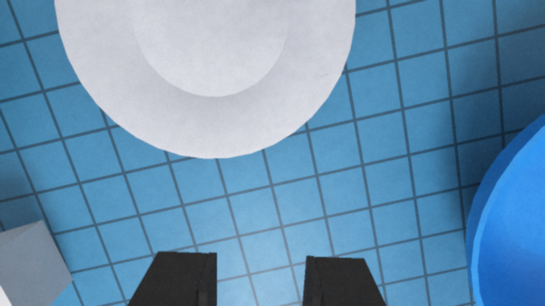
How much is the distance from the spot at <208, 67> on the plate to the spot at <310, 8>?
~6.1 centimetres
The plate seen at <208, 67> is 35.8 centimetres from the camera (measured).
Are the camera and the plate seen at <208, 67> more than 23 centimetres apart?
yes
